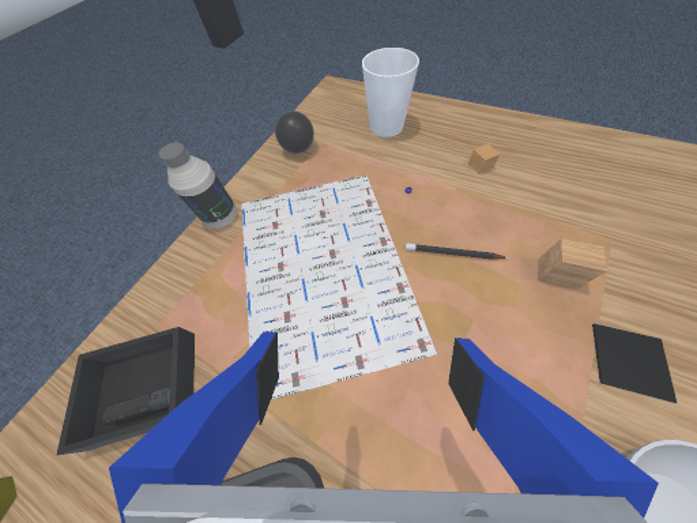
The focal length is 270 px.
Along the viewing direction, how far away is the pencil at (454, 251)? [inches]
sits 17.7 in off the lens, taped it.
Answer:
17.7
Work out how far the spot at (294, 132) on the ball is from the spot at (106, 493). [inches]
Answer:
24.5
